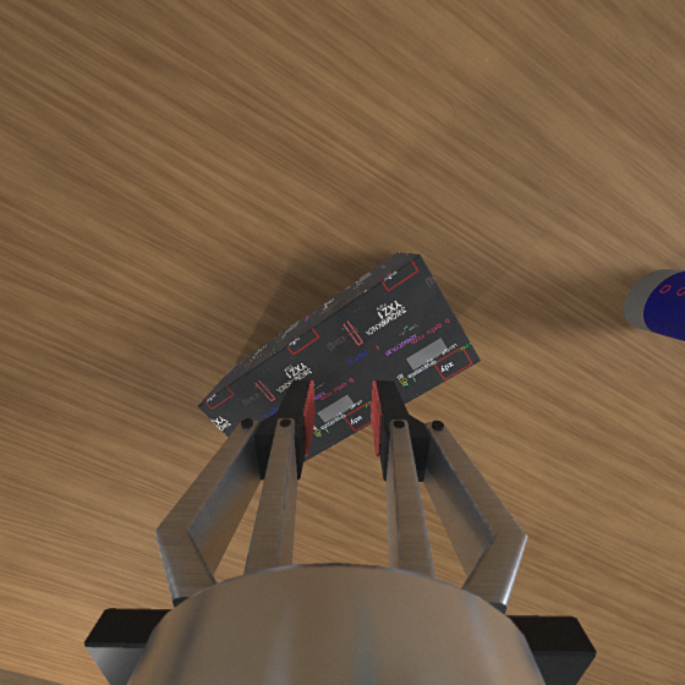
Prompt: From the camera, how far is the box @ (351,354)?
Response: 15.9 centimetres.

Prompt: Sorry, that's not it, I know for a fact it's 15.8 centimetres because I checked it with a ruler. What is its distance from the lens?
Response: 15.8 centimetres.

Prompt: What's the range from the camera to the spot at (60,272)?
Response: 20.3 centimetres.

